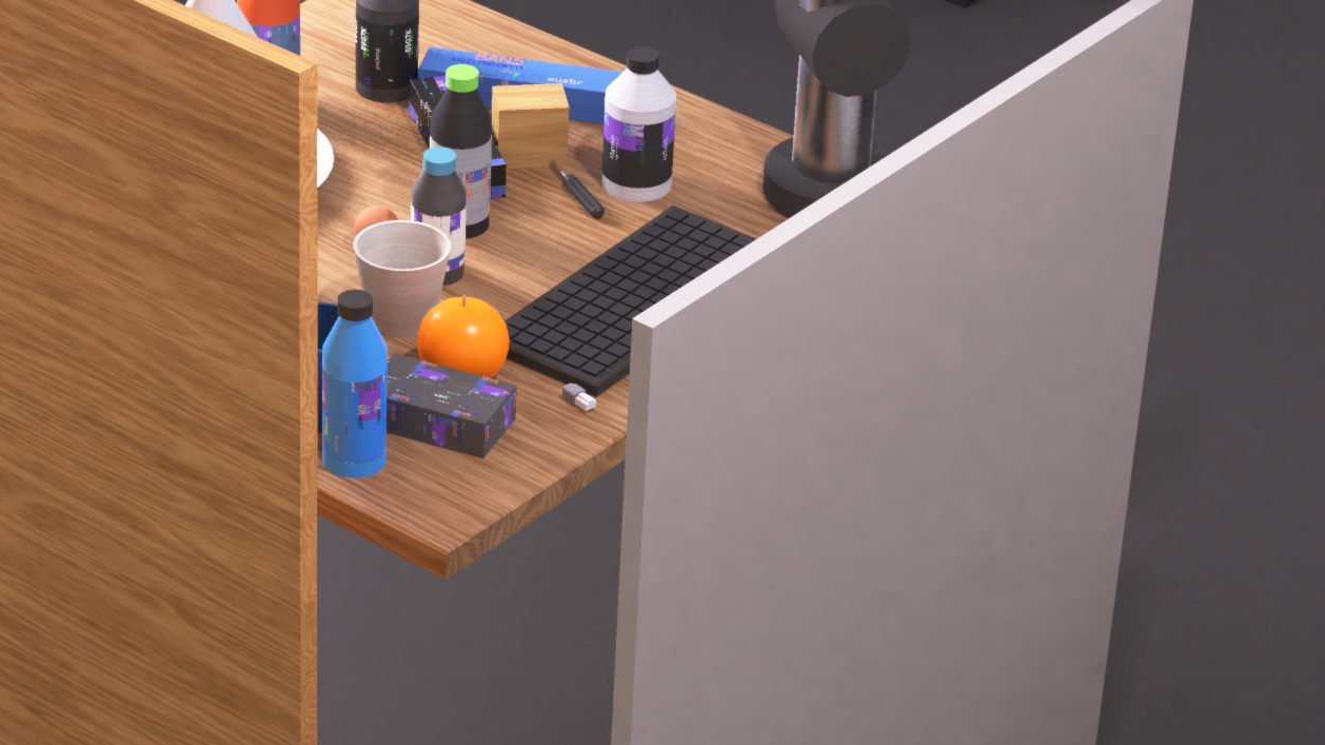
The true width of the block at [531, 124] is 0.07 m.
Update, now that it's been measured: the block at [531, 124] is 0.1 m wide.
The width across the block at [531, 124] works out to 0.1 m.
